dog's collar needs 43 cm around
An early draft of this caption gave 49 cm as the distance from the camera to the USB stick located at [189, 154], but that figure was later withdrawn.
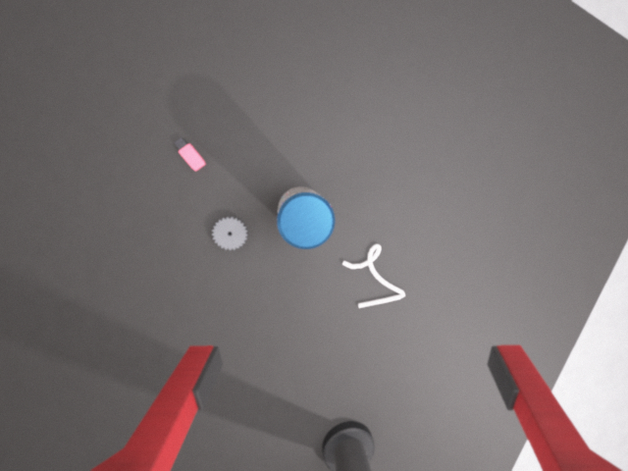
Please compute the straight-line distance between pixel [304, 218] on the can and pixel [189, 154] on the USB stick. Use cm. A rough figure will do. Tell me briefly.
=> Roughly 20 cm.
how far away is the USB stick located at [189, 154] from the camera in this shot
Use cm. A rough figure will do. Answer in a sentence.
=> That's 46 cm.
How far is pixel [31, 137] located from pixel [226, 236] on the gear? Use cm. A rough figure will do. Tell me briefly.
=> About 26 cm apart.
